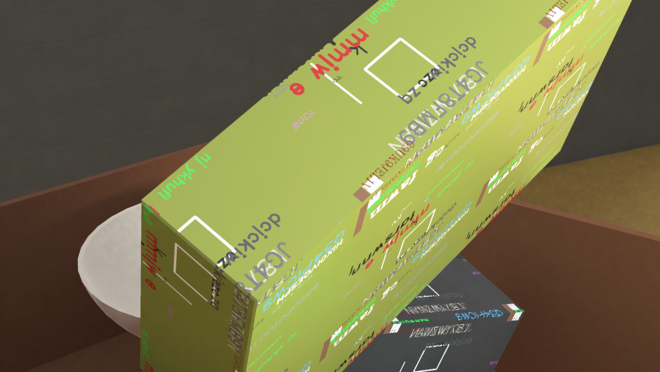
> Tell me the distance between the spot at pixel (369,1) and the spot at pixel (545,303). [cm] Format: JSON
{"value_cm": 254.1}
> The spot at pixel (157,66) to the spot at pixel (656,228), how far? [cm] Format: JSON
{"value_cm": 121.1}
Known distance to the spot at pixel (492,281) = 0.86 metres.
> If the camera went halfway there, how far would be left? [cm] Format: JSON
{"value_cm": 43}
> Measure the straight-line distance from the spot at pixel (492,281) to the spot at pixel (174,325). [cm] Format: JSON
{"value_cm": 37.4}
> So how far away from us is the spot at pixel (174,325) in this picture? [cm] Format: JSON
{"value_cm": 52.2}
